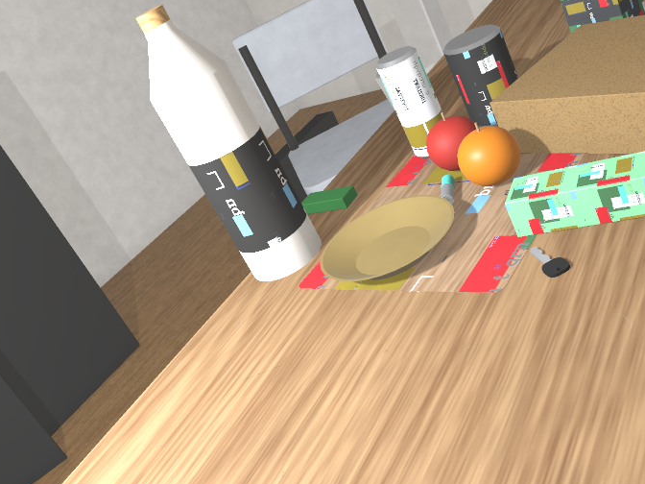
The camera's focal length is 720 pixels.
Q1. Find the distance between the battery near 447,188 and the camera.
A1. Estimated at 76.9 cm.

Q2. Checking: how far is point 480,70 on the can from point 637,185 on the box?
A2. ~32.1 cm

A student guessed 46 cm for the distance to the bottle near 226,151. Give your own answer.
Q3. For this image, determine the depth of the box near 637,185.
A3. Around 57.8 cm.

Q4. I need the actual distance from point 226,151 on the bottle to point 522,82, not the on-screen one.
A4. About 33.6 cm.

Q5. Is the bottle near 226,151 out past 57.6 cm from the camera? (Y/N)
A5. Y.

